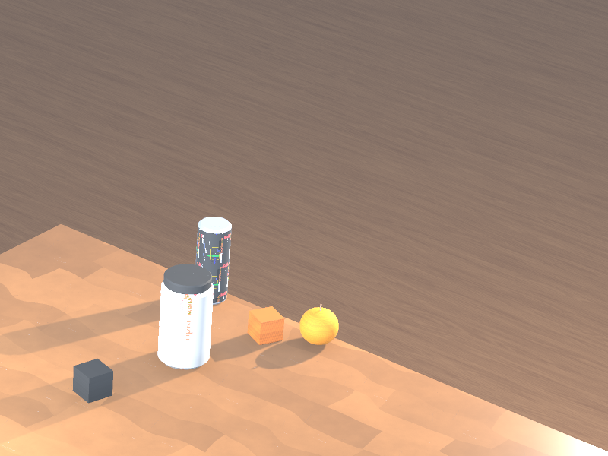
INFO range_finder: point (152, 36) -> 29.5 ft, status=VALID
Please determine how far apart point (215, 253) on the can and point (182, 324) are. Approximately 0.9 ft.
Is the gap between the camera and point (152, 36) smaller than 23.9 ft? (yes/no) No.
